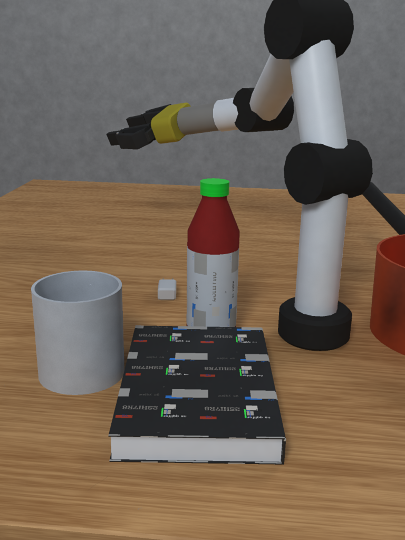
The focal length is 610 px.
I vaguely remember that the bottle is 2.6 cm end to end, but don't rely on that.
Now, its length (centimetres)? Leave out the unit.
15.6

